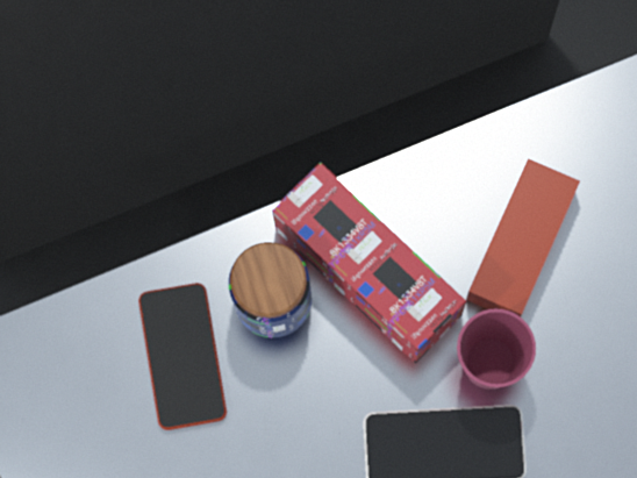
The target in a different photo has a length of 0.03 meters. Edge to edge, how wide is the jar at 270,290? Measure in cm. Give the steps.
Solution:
Depth ≈ 171.2 cm
Endpoints: (231, 299), (309, 280)
Span in the image = √((309 − 231)² + (299 − 280)²) = 80 px
Focal length ≈ 1790 px
True span = depth × span in the image / focal length = 171.2 × 80 / 1790 = 7.7 cm
